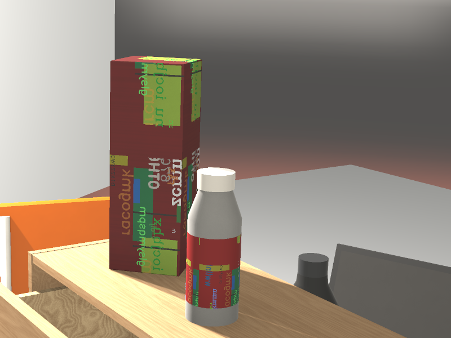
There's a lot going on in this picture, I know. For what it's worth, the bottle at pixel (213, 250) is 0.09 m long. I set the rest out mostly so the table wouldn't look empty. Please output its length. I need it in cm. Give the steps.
Real size ≈ 9.0 cm (from the question)
So the length is 9.0 cm.
